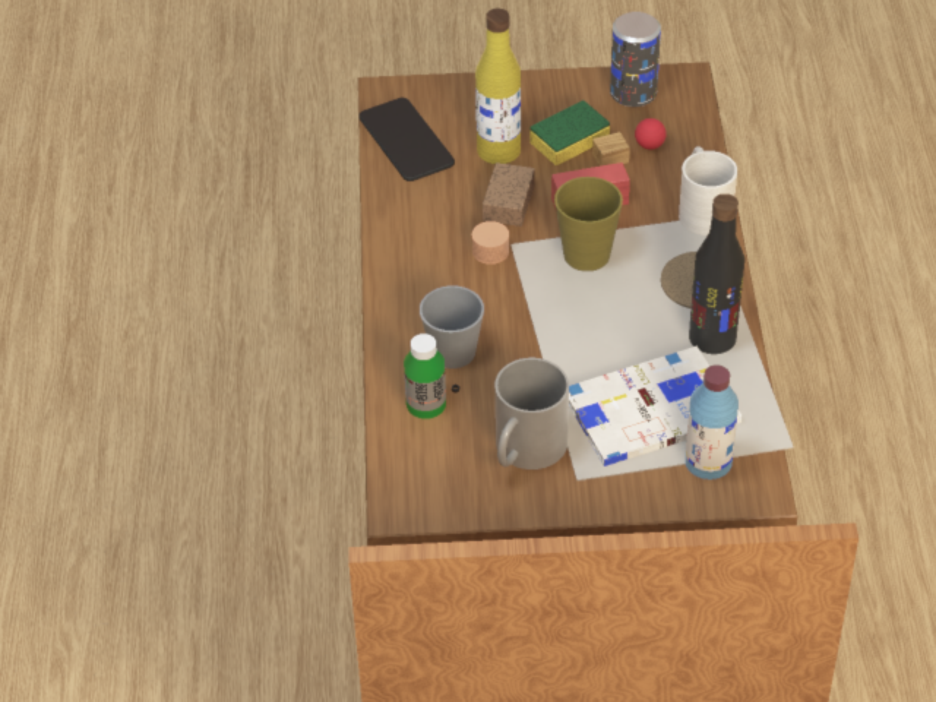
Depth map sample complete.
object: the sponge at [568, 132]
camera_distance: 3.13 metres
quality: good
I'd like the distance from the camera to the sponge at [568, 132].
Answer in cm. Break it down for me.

Distance = 313.0 cm (from the question)
So the depth is 313.0 cm.
